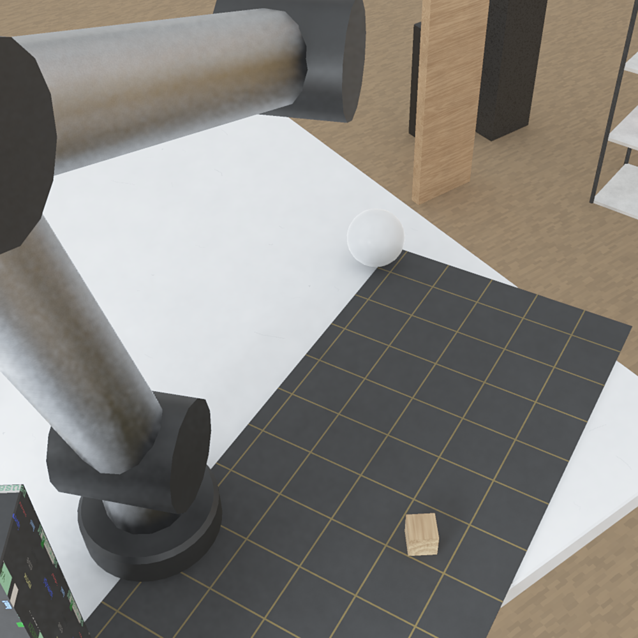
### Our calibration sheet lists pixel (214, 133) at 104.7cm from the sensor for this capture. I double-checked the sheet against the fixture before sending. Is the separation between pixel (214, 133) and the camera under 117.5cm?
Yes

